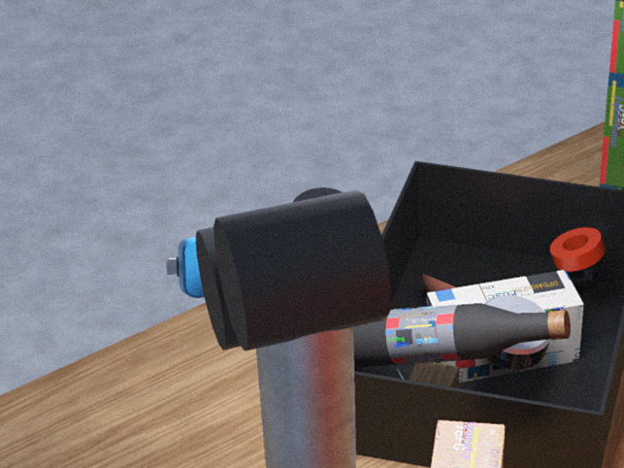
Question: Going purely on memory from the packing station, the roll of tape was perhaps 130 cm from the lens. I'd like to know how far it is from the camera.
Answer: about 177 cm

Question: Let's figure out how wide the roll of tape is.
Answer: about 6 cm

